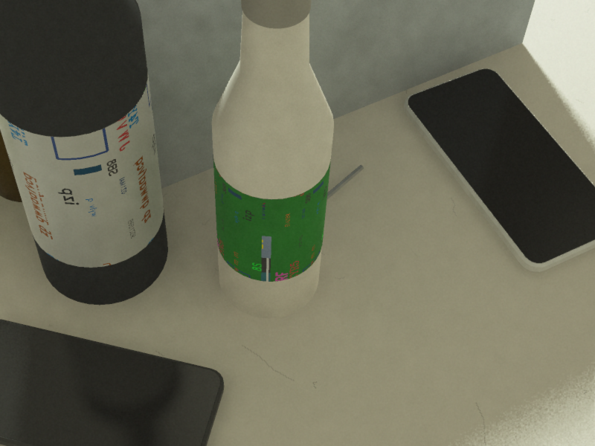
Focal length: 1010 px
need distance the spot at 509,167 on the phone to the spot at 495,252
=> Approx. 6.3 centimetres.
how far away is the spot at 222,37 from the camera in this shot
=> Approx. 56.7 centimetres.
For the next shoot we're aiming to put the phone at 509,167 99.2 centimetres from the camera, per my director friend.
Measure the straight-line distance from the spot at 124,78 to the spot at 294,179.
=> Approx. 9.3 centimetres.
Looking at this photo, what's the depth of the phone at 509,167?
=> Approx. 65.2 centimetres.
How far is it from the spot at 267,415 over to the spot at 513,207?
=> Approx. 20.7 centimetres.
